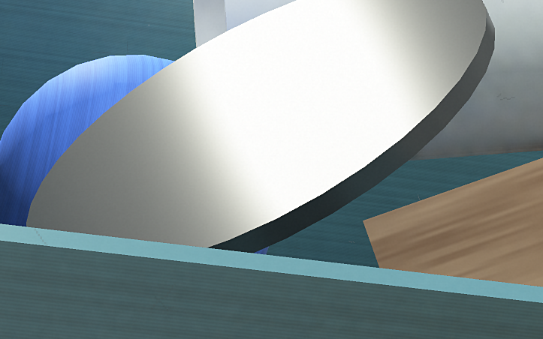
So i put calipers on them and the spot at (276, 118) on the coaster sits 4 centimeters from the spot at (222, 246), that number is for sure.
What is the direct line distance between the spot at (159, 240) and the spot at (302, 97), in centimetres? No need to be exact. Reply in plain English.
The spot at (159, 240) and the spot at (302, 97) are 4 centimeters apart.

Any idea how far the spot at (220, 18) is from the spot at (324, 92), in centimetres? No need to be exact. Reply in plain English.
The Euclidean distance from the spot at (220, 18) to the spot at (324, 92) measures 21 centimeters.

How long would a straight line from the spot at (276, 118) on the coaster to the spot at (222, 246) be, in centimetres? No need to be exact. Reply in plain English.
Straight-line distance, the spot at (276, 118) on the coaster to the spot at (222, 246): 4 centimeters.

